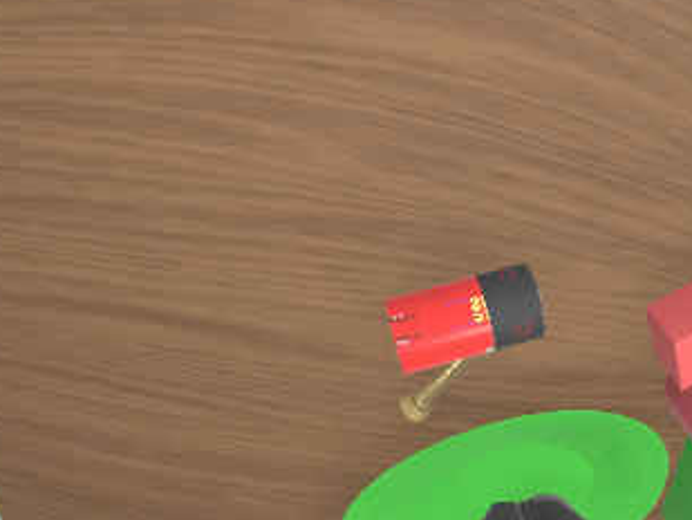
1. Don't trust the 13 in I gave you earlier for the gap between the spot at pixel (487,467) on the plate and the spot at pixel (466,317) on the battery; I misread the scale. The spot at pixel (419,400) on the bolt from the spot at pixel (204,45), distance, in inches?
7.3 in
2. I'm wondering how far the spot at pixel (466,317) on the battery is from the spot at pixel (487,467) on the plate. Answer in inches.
5.4 in
